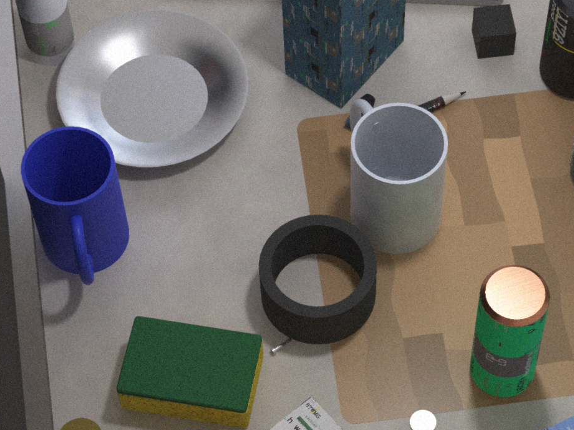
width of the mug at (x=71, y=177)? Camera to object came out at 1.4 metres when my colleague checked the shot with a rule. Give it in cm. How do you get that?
Distance from the camera ≈ 140.0 cm (as stated)
Endpoints: (33, 216), (121, 194)
Size in pixels = √((121 − 33)² + (216 − 194)²) = 91 px
Focal length ≈ 1790 px
Actual size = distance from the camera × size in pixels / focal length = 140.0 × 91 / 1790 = 7.1 cm
